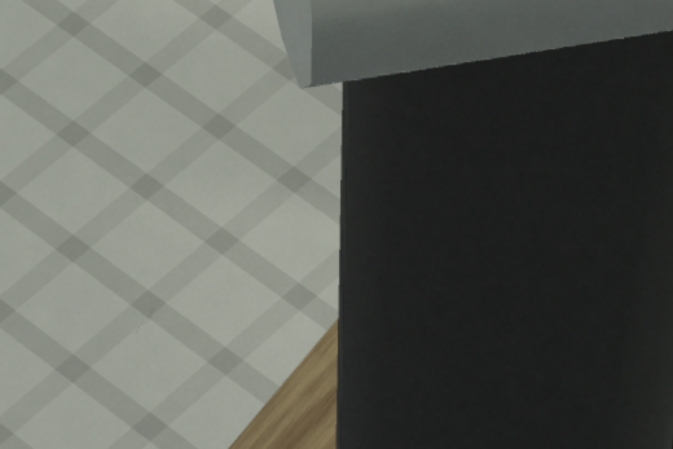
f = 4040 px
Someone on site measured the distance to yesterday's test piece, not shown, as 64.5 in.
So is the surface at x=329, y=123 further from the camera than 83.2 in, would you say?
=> no
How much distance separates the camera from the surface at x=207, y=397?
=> Looks like 50.2 in.
